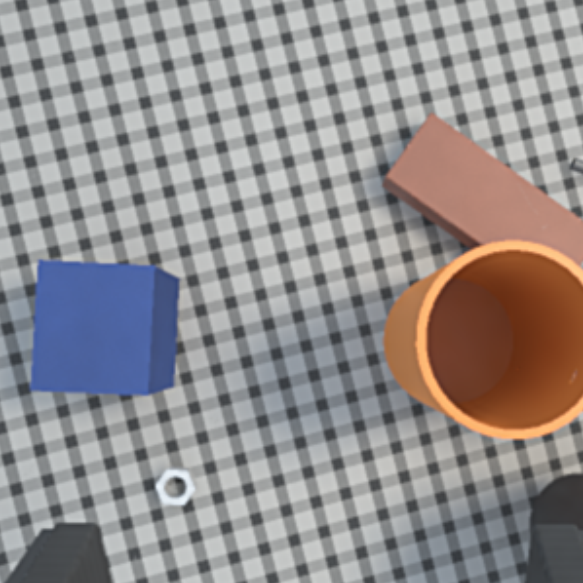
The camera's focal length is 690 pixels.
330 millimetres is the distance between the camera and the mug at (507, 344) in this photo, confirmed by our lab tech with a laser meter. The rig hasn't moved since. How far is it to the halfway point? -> That comes to 165 millimetres.
